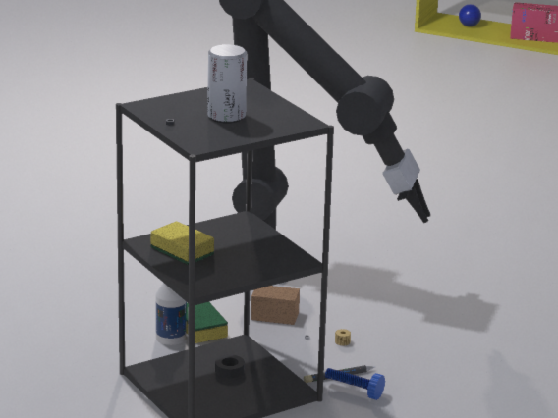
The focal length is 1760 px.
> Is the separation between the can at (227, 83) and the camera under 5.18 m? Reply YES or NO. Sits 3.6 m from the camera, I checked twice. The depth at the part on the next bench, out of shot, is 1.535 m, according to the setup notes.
YES.
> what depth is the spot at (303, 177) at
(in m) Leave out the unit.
5.04
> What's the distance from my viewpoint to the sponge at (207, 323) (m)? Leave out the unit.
4.14
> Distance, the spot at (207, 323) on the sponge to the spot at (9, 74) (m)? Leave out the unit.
1.89
